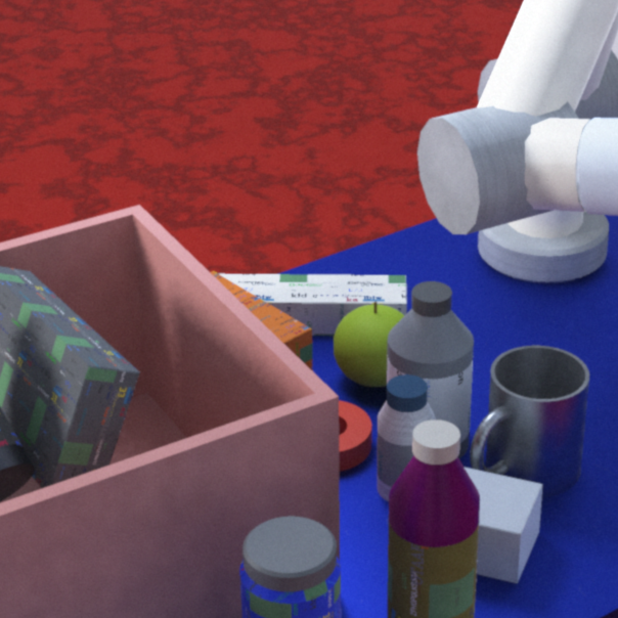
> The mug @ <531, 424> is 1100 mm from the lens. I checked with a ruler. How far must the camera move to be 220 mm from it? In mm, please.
880 mm
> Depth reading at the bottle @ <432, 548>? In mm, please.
953 mm
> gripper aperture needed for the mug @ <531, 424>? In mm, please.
67 mm
